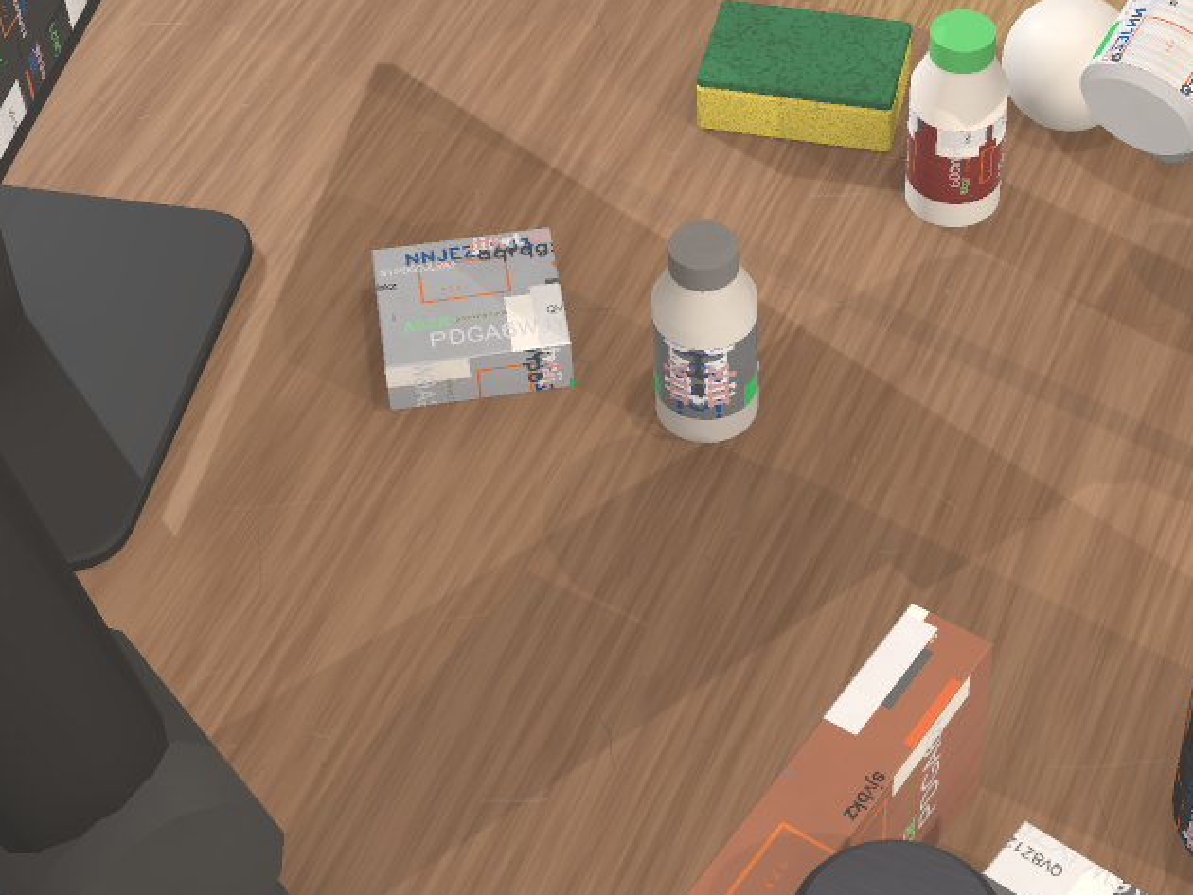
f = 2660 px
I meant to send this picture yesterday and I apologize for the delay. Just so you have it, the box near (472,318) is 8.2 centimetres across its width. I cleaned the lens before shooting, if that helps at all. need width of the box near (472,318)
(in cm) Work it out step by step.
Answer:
Real size ≈ 8.2 cm (as stated)
There's nothing to calculate: the width is 8.2 cm.
